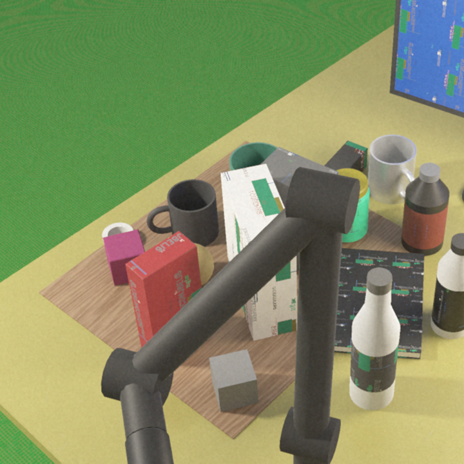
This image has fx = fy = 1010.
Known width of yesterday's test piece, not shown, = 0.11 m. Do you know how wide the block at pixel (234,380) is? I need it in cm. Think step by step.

Depth ≈ 131.7 cm
Edges: (213, 385), (255, 375)
Size in pixels = √((255 - 213)² + (385 - 375)²) = 43 px
True size = depth · size in pixels / focal length = 131.7 · 43 / 1010 = 5.6 cm
